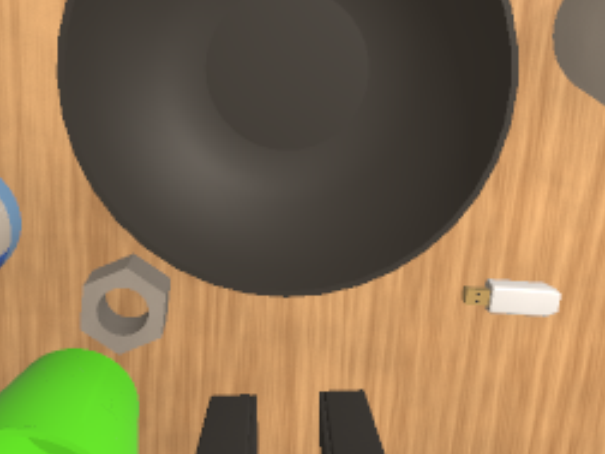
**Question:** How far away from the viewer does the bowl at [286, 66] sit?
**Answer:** 334mm

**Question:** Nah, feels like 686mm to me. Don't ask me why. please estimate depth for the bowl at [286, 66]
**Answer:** 334mm

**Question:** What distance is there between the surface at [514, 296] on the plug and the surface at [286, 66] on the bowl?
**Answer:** 160mm

